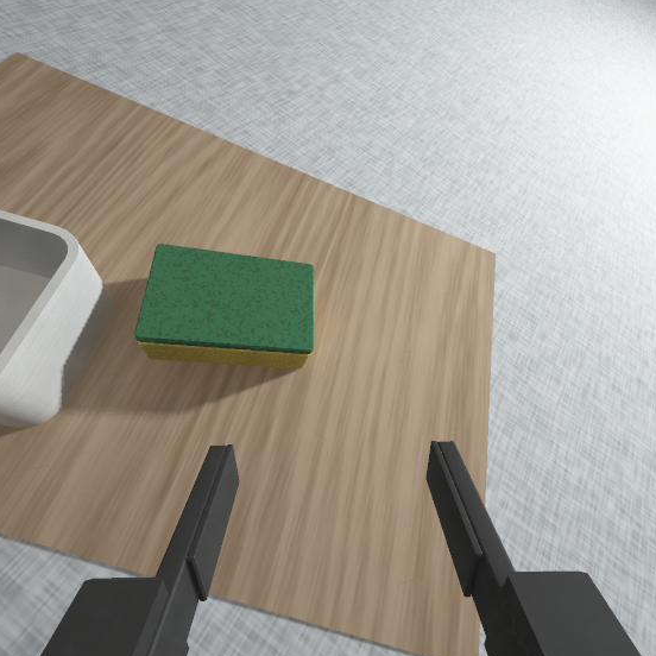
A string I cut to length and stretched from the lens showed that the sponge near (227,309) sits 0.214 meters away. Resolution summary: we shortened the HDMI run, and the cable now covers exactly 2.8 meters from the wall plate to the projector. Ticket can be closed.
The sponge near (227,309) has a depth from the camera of 0.214 meters.
